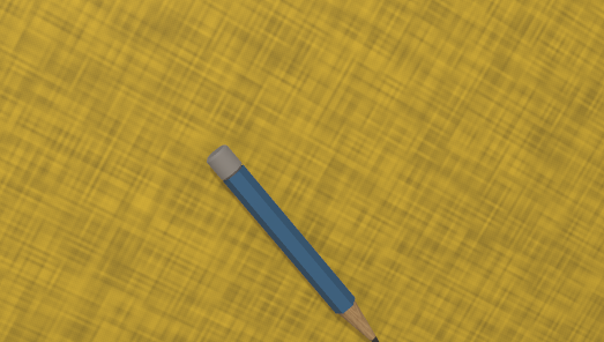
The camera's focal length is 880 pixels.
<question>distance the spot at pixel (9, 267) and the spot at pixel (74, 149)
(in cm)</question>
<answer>5.4</answer>
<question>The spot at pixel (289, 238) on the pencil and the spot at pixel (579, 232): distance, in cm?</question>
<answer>13</answer>
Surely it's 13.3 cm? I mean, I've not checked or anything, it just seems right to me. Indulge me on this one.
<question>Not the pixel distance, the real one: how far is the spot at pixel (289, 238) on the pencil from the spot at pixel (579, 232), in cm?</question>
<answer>13</answer>
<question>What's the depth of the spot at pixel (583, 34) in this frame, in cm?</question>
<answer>36.5</answer>
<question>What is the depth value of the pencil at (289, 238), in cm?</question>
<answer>35.3</answer>
